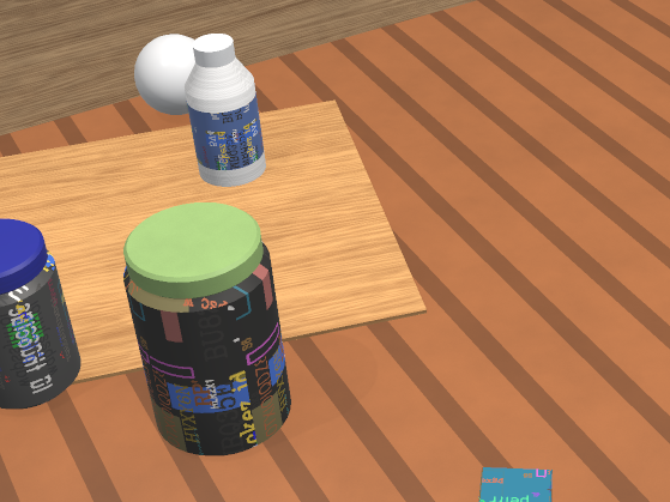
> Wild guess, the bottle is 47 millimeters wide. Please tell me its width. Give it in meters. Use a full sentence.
The span of the bottle from edge to edge is 0.05 metres.
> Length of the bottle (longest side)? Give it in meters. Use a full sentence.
The overall length of the bottle works out to 0.117 metres.
